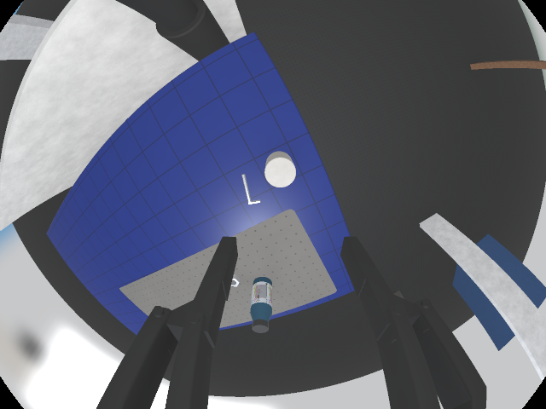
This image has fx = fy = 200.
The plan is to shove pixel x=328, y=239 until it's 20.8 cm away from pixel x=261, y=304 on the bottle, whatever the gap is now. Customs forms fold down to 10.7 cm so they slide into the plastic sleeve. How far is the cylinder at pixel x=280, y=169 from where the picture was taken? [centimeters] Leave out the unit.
26.5
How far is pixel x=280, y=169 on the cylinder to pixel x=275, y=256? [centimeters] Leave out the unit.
19.4
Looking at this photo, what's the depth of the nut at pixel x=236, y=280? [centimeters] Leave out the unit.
40.1
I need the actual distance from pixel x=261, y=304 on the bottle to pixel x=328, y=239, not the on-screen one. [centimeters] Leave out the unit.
17.8
